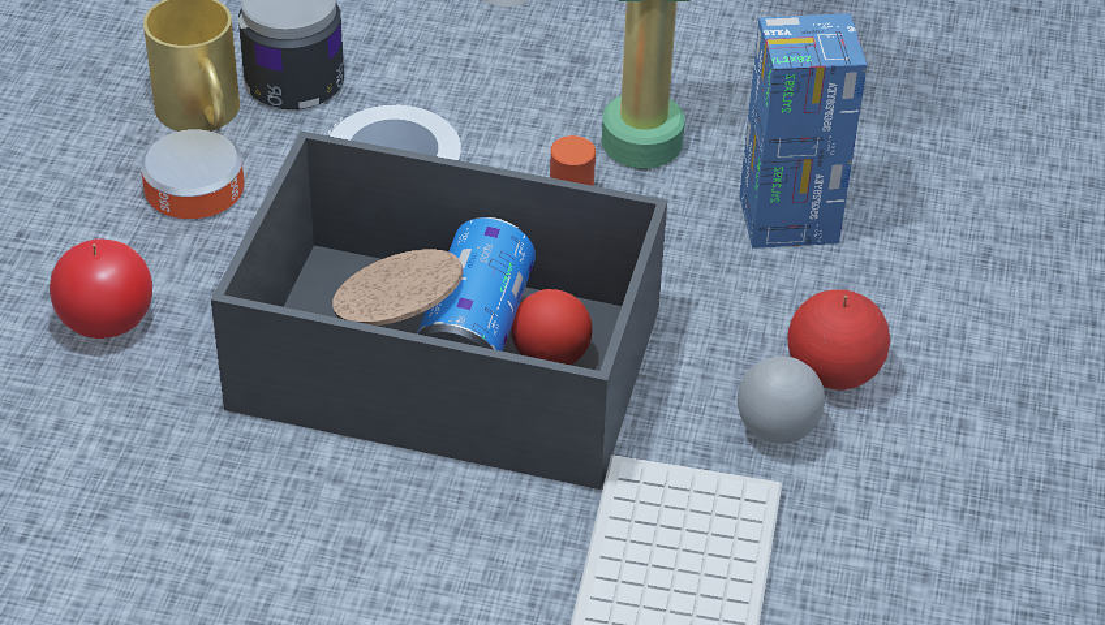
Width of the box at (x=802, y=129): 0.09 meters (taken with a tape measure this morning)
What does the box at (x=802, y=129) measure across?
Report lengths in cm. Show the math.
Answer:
Actual size = 9.0 cm (given)
So the width is 9.0 cm.
